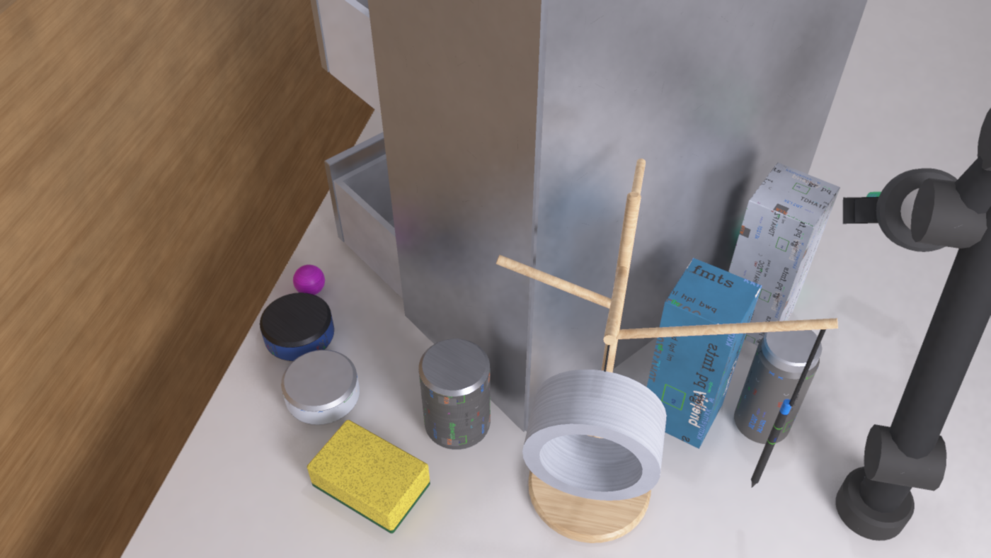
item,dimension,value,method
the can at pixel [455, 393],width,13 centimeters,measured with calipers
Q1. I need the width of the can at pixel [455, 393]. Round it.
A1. 13 centimeters.

